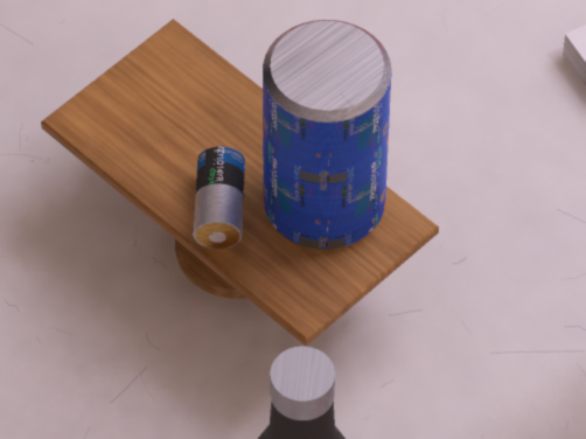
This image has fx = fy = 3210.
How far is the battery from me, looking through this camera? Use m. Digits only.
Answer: 1.71
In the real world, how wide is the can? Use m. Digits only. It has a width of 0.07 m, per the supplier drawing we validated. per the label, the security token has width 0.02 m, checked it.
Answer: 0.07
